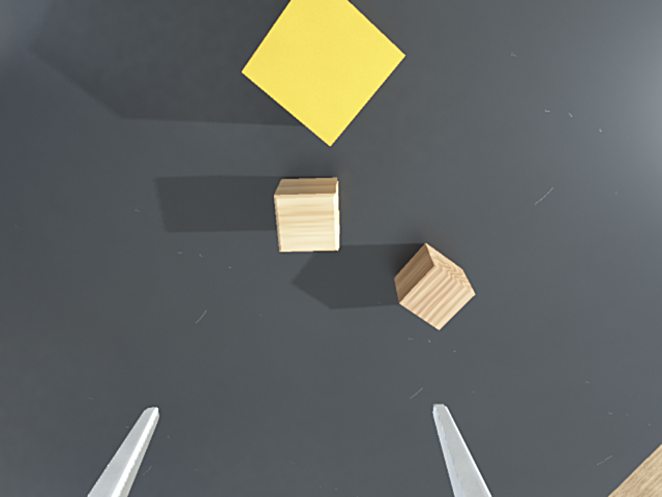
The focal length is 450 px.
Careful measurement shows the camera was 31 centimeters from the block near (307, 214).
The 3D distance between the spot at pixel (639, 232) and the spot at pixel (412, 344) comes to 20.2 centimeters.
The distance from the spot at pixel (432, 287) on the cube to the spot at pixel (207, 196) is 18.6 centimeters.
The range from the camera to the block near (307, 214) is 31 centimeters.
